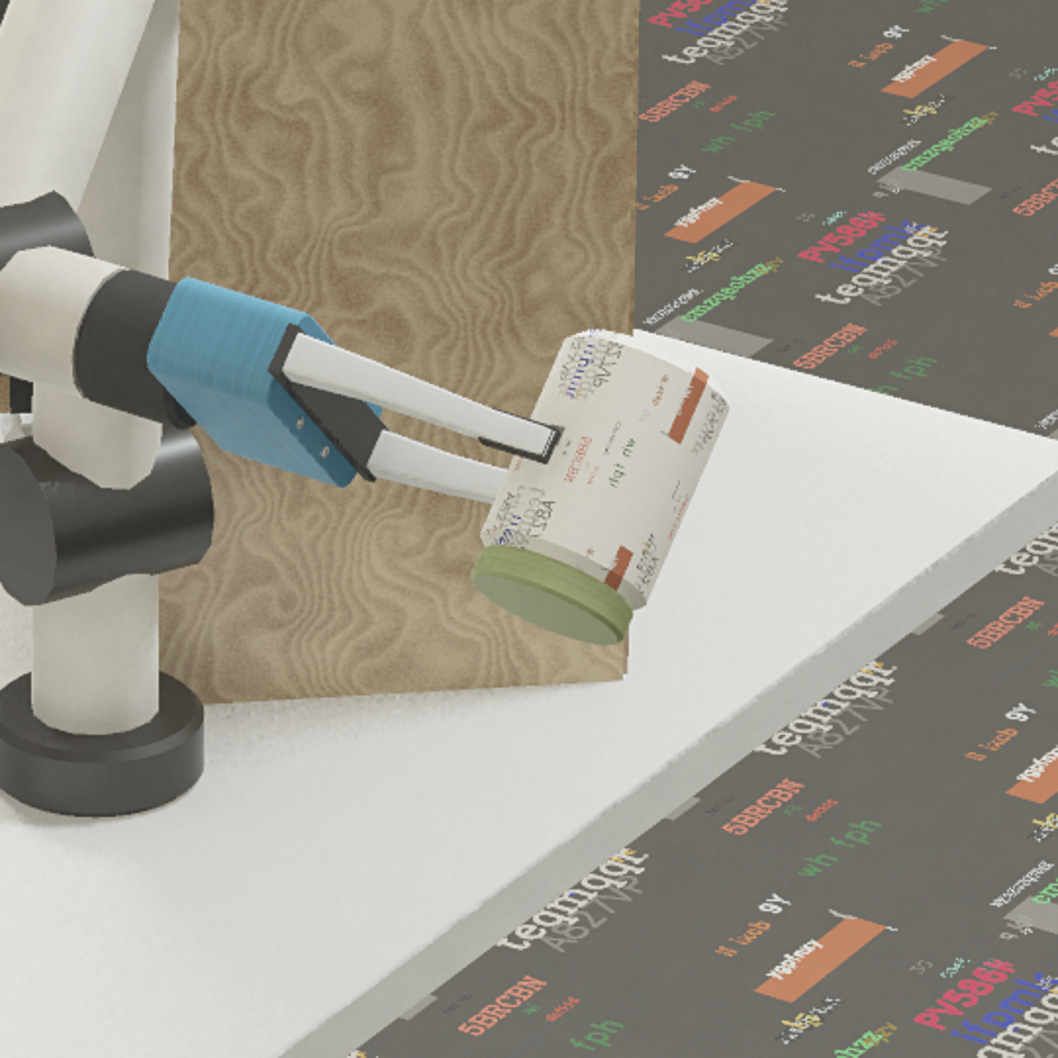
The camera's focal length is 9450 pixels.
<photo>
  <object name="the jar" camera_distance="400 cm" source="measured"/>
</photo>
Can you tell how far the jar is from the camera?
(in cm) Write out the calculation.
Distance from the camera = 400.0 cm (from the question)
No estimate is needed, so the answer is 400.0 cm.
